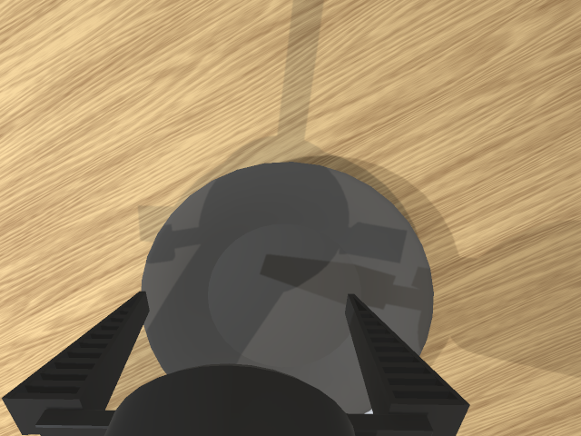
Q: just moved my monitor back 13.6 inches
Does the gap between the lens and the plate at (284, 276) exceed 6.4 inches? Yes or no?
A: yes
